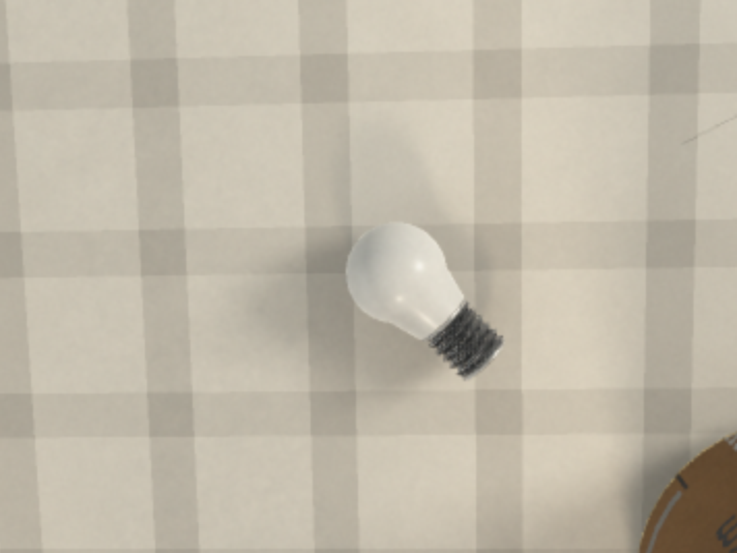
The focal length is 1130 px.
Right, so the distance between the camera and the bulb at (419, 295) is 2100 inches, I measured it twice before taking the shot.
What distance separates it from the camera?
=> That 2100 inches doesn't fit this picture. I'd estimate 8.4 inches.
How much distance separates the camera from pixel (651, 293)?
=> ~9 inches
